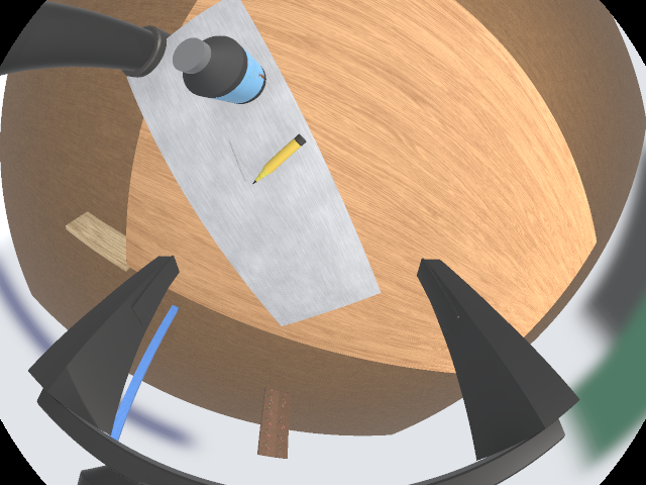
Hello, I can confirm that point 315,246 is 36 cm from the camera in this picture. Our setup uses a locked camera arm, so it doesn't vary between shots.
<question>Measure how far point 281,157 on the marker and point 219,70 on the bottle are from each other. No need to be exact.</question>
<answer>15 cm</answer>
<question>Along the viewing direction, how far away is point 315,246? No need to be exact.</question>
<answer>36 cm</answer>
